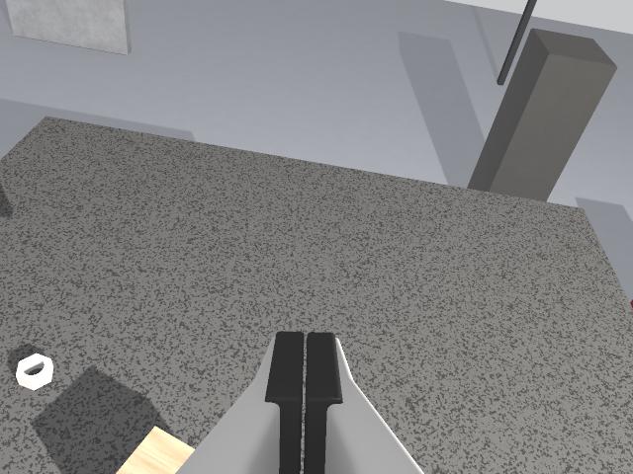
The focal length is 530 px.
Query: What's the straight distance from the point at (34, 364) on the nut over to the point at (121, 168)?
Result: Roughly 20.1 cm.
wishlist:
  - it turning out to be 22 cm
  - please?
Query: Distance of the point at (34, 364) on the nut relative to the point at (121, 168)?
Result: Roughly 20.1 cm.
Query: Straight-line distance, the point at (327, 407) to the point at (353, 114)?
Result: Roughly 254.4 cm.
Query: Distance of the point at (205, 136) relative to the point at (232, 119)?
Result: Roughly 19.5 cm.
